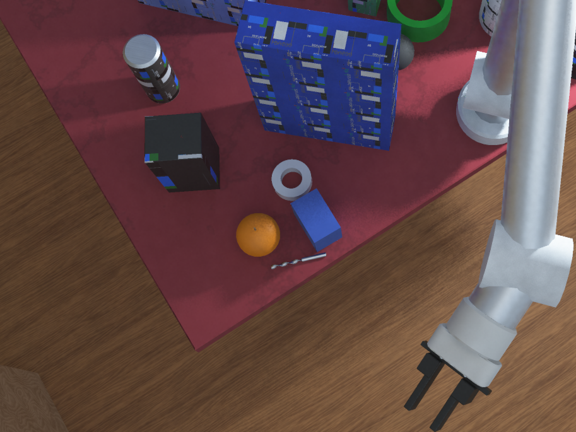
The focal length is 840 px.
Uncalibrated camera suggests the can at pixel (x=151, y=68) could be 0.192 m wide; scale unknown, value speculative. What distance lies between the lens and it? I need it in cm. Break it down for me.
True size ≈ 5.1 cm
Edge pixels: (136, 77), (167, 60)
Size in the image = √((167 − 136)² + (77 − 60)²) = 35 px
Depth = focal length × true size ÷ size in the image = 840 × 5.1 ÷ 35 = 122.4 cm
